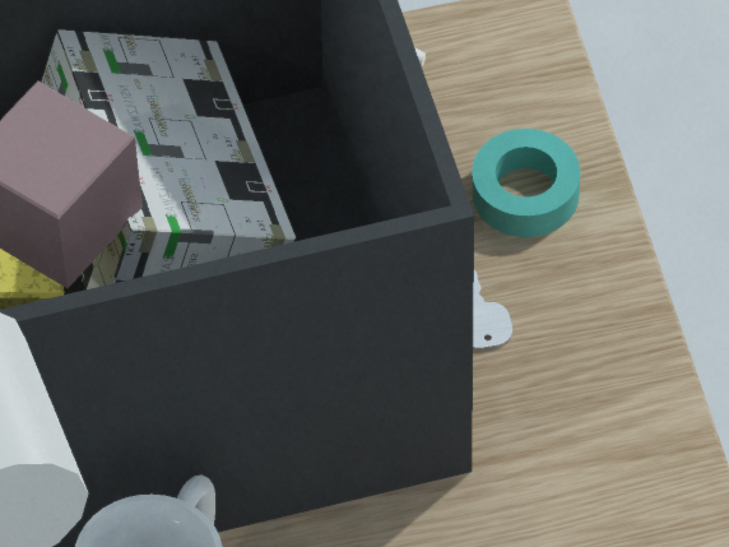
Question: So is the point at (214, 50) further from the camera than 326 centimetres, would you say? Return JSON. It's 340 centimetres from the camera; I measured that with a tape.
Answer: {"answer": true}

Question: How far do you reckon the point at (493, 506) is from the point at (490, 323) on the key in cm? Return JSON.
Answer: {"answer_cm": 12}

